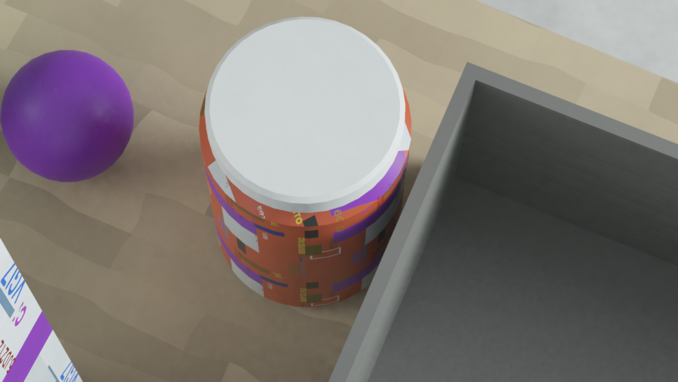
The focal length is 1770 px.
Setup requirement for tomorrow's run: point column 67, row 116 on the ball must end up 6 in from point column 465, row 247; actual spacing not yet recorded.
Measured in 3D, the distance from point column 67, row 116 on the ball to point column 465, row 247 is 7.4 in.
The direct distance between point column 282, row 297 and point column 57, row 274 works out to 4.1 in.
